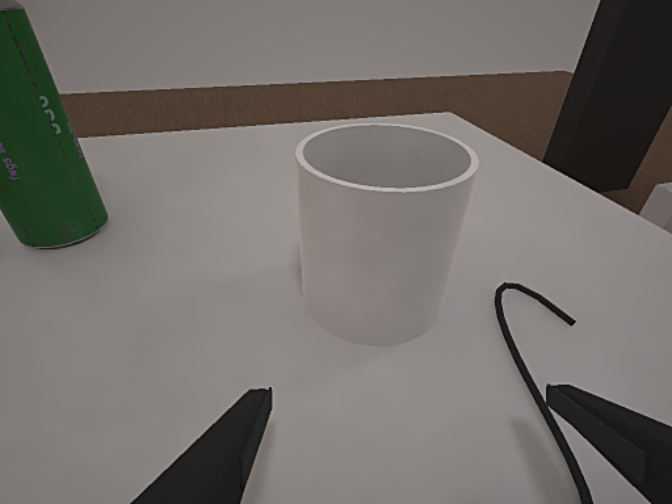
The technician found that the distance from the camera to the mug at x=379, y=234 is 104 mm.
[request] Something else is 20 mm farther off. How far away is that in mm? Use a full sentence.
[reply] That would be 124 mm.
